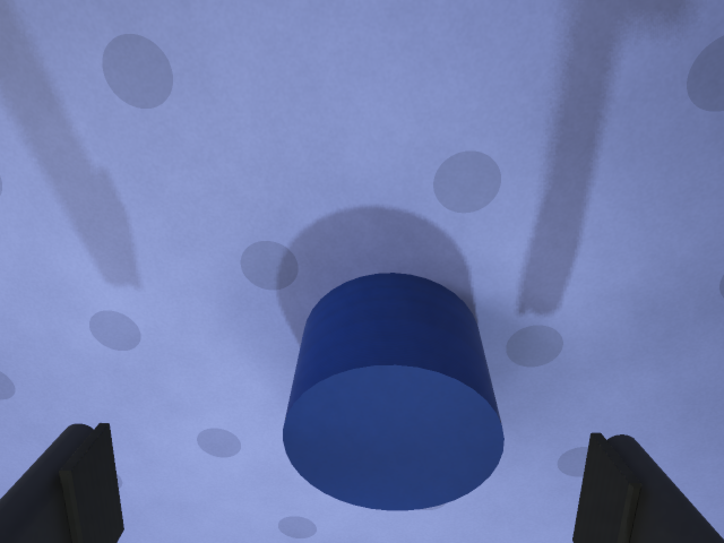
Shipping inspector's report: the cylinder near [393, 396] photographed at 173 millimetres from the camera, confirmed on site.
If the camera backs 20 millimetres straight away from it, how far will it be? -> 193 millimetres
